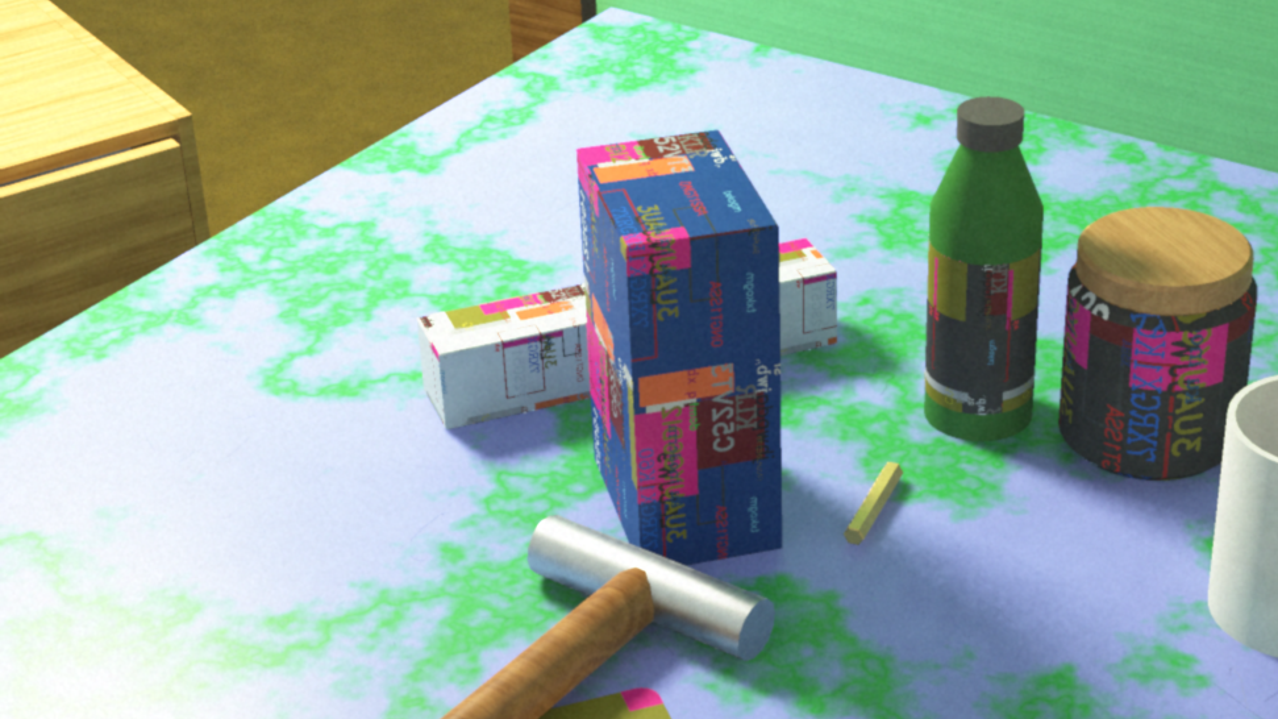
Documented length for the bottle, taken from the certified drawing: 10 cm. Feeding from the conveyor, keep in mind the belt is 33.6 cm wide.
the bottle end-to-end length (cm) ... 10
